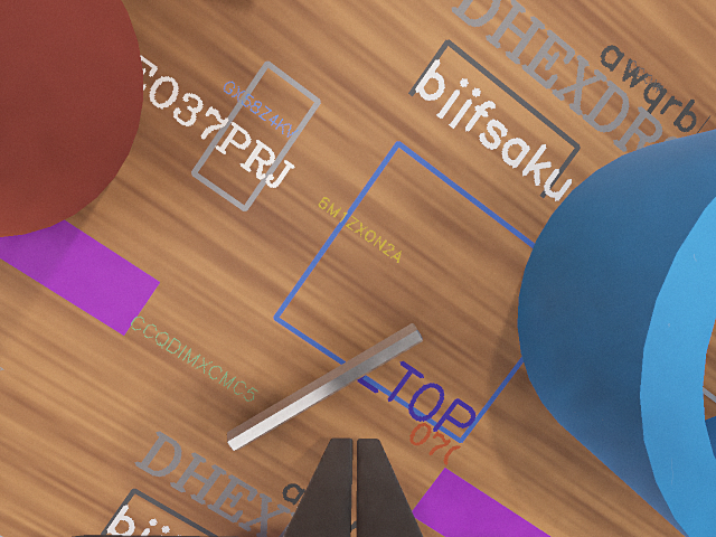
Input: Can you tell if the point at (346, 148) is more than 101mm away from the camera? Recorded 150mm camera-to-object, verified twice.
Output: Yes.
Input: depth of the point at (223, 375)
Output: 157mm.
